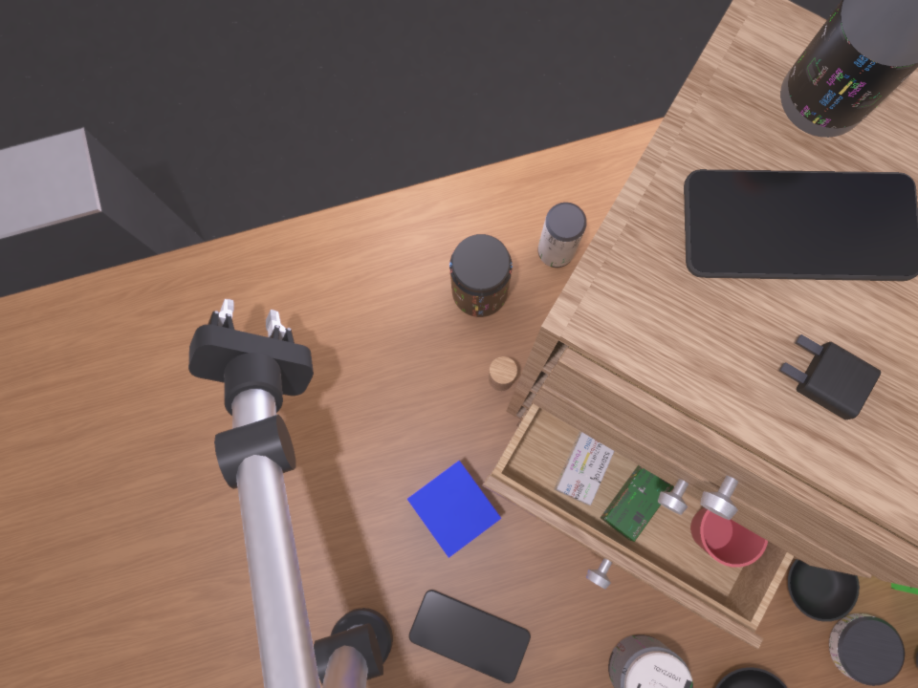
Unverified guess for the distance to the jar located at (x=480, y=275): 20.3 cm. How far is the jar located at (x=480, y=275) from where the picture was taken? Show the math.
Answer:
True size ≈ 7.5 cm
Edge pixels: (450, 275), (511, 275)
Size in the image = 511 - 450 = 61 px
Focal length ≈ 840 px
Depth = focal length · true size / size in the image = 840 · 7.5 / 61 = 103.3 cm
